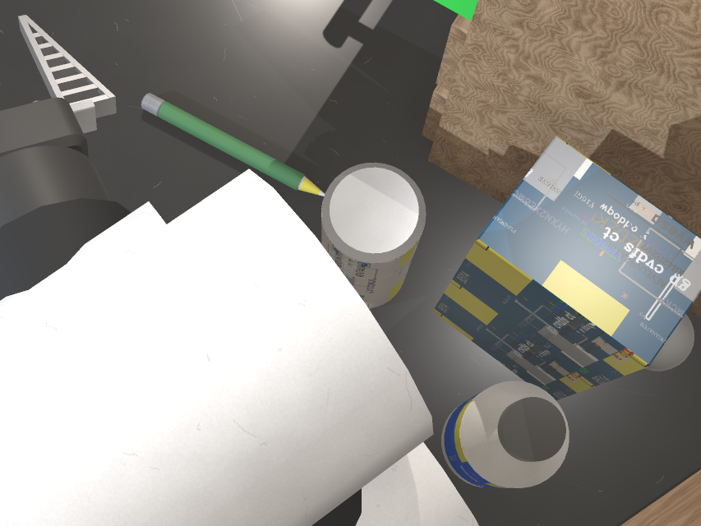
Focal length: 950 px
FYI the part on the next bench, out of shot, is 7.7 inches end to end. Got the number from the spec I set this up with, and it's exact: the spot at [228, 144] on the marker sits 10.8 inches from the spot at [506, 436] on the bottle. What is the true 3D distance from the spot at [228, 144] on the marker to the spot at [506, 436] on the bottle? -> 10.8 inches
